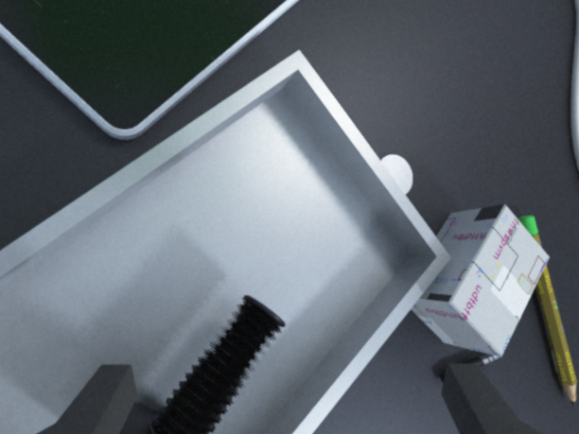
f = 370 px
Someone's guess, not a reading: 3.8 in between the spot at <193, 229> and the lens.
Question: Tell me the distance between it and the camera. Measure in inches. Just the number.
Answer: 6.2

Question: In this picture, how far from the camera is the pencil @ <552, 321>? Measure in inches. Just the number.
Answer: 9

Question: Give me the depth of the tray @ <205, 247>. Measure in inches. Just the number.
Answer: 6.2

